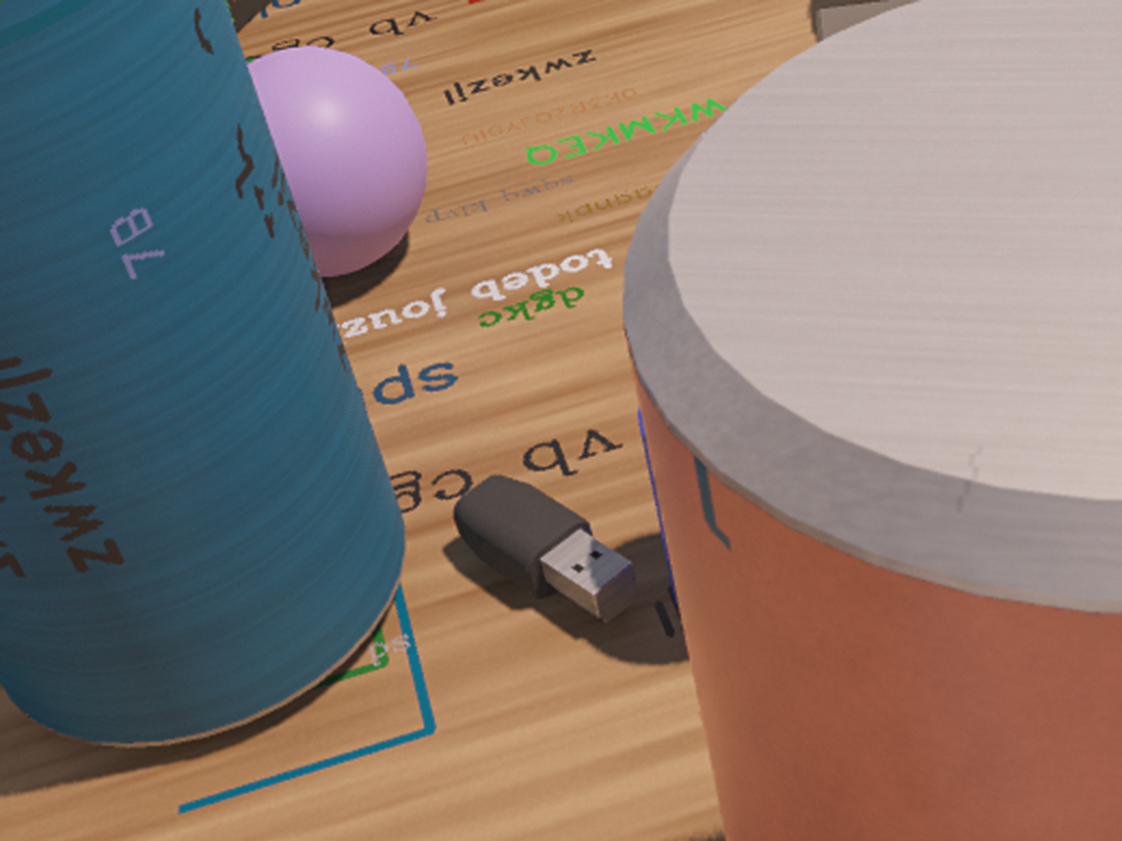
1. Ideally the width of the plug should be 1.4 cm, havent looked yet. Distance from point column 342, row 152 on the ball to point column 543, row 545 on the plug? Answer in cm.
9.5
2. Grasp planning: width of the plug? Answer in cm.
1.3
